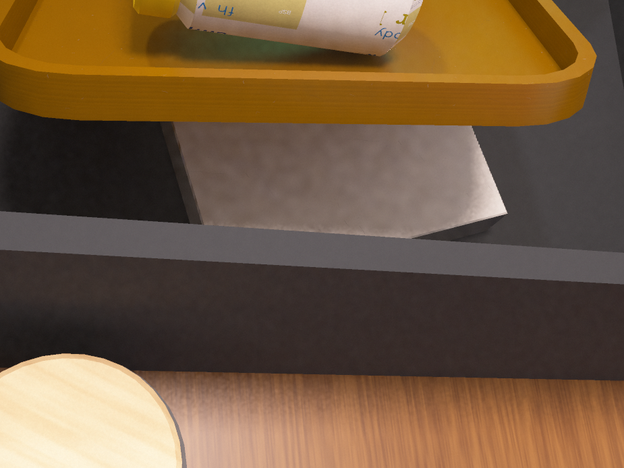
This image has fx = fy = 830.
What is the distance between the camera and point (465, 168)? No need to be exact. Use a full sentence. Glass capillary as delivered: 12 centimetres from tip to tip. The scene depth at point (465, 168) is 44 centimetres.
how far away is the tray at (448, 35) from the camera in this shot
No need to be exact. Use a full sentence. Seen from the camera, the tray at (448, 35) lies at a depth of 35 centimetres.
